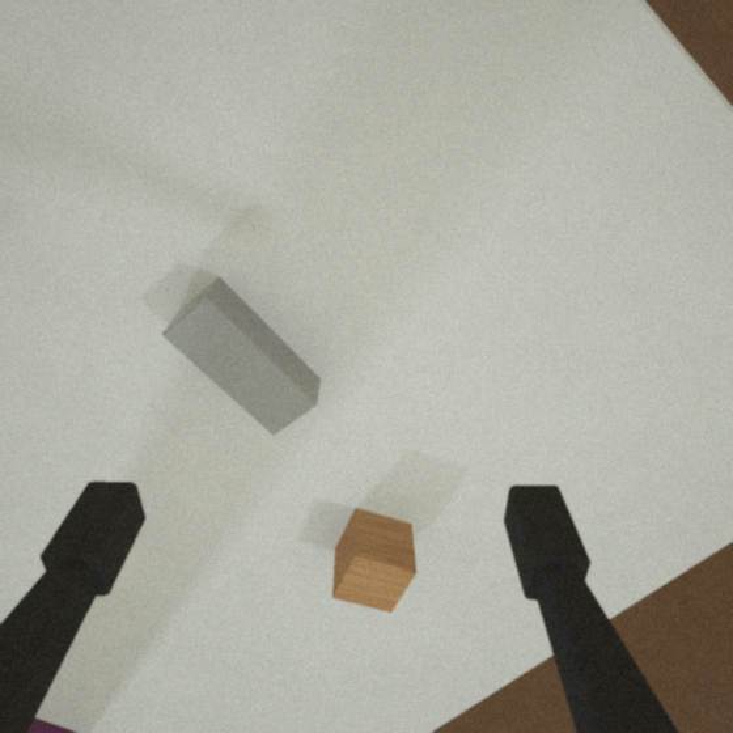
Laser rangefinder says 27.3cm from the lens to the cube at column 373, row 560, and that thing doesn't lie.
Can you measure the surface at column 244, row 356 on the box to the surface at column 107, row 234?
approx. 7.5cm
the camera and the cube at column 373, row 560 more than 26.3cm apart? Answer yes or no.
yes
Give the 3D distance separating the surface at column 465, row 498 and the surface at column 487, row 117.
approx. 19cm
